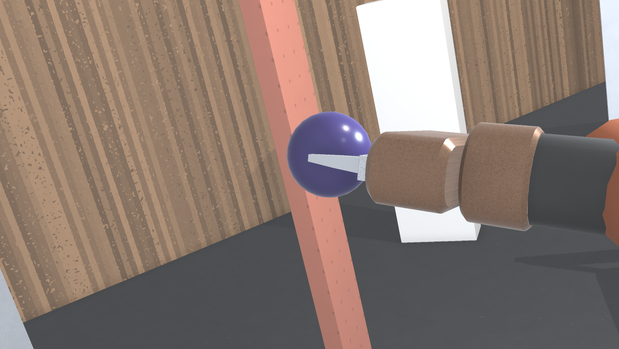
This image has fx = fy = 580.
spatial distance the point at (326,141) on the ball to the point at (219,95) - 2.467 m
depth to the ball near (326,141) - 0.423 m
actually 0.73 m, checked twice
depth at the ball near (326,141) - 0.73 m
